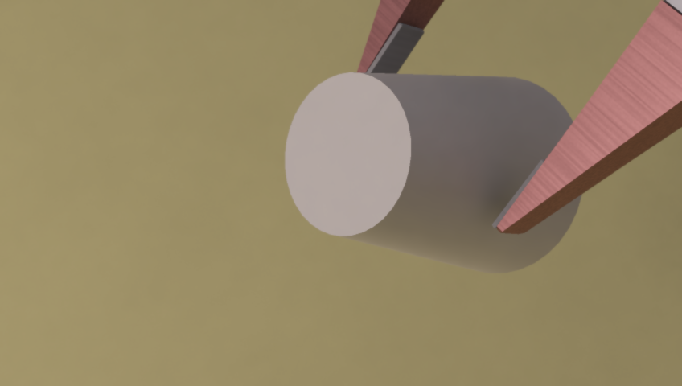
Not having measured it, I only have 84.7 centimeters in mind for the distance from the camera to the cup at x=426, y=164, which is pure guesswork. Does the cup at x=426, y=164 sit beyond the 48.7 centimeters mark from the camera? no
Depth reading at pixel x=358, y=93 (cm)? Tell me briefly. Depth: 32.4 centimeters.
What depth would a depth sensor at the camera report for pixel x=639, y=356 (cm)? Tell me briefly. 49.3 centimeters or so.
